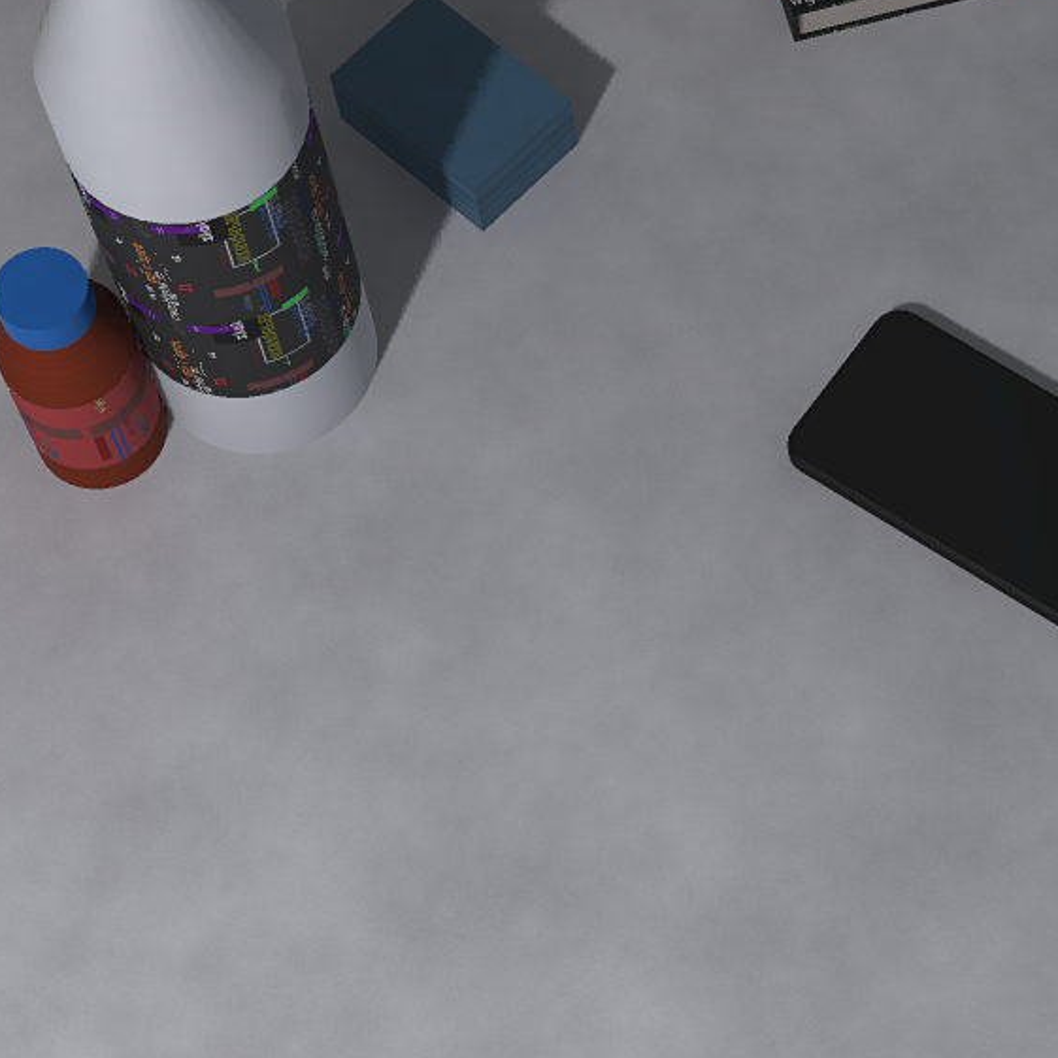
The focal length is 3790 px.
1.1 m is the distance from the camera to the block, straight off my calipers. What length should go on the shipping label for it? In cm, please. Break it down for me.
Depth ≈ 110.0 cm (as stated)
Endpoints: (368, 39), (540, 177)
Size in the image = √((540 - 368)² + (177 - 39)²) = 221 px
True size = depth × size in the image / focal length = 110.0 × 221 / 3790 = 6.4 cm
